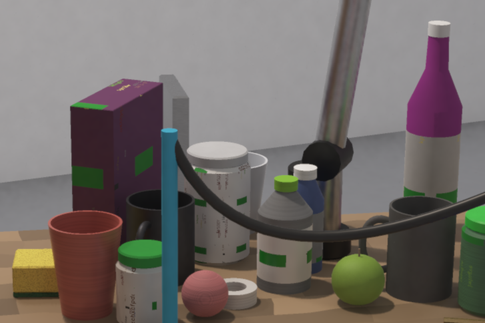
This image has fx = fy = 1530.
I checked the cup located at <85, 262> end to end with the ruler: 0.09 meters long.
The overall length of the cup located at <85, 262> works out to 0.09 meters.
